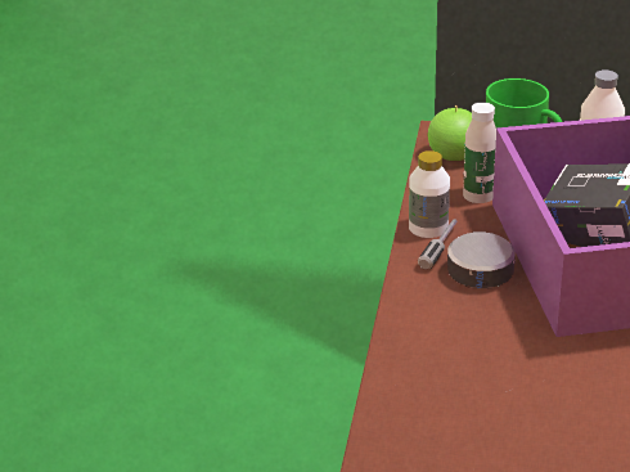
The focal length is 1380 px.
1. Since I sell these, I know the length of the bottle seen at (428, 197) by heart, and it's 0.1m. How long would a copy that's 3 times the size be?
0.3m
